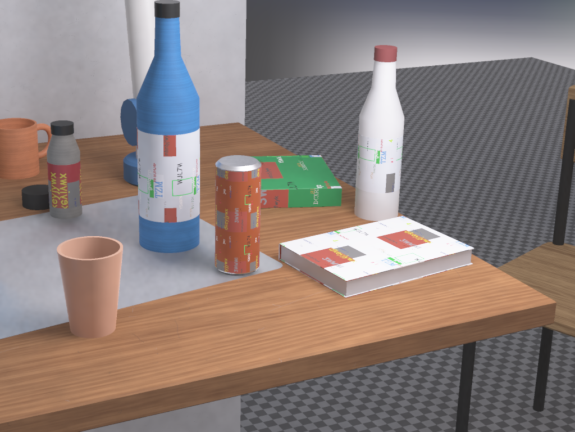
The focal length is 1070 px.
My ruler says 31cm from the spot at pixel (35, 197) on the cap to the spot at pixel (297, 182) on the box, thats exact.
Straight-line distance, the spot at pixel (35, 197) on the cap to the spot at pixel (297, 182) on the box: 31cm.
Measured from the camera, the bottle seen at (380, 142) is 121cm away.
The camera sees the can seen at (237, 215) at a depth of 105cm.
